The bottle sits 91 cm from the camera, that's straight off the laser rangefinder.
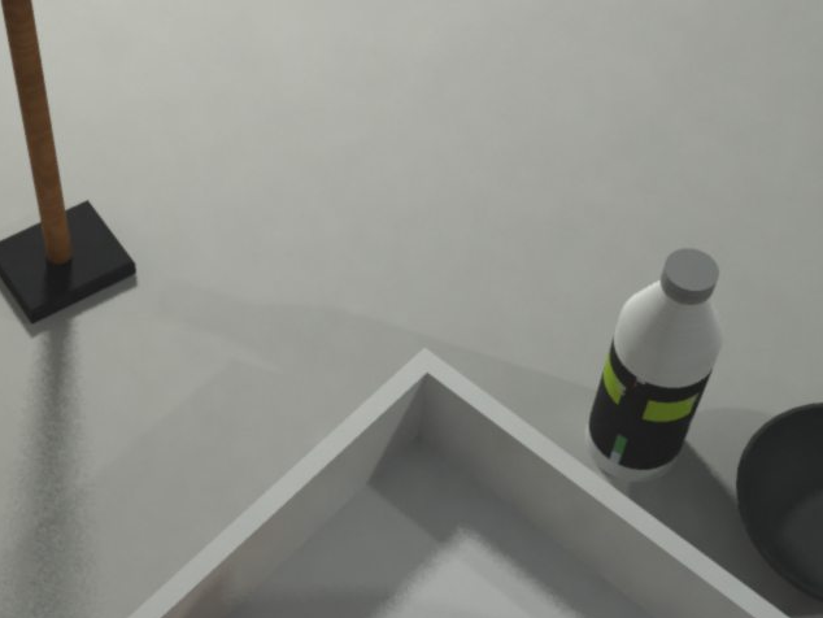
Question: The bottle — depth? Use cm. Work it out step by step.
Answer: Depth = 91.0 cm (from the question)
No estimate is needed, so the answer is 91.0 cm.
